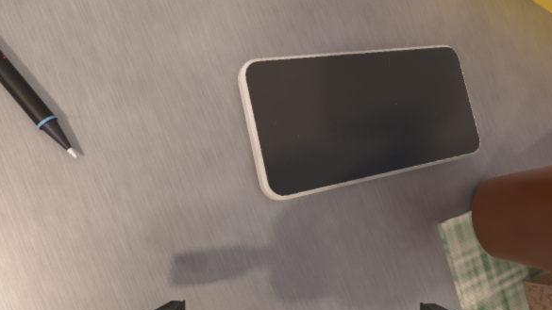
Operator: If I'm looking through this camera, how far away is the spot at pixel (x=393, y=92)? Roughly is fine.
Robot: 23 cm.
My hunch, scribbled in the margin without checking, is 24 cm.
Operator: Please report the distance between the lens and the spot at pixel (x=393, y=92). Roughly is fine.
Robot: 23 cm.
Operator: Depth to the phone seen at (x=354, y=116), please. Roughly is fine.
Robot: 22 cm.
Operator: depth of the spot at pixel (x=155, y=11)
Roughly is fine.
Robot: 19 cm.
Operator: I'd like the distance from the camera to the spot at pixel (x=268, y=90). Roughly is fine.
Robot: 20 cm.
